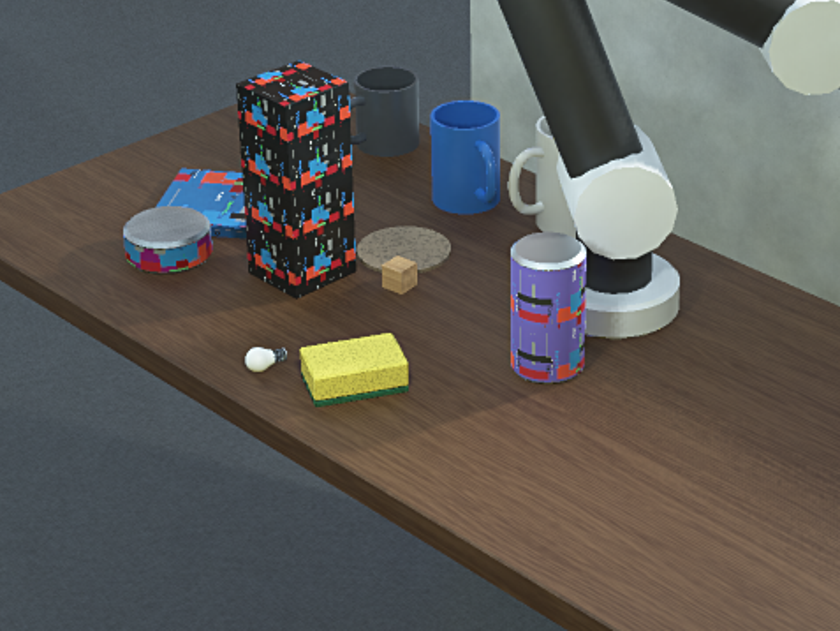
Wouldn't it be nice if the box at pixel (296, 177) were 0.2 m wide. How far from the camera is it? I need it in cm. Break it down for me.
Actual size ≈ 10.1 cm
Endpoints: (244, 183), (351, 176)
Size in pixels = sqrt((351 - 244)^2 + (183 - 176)^2) = 107 px
Focal length ≈ 2160 px
Distance from the camera = focal length * actual size / size in pixels = 2160 * 10.1 / 107 = 203.9 cm
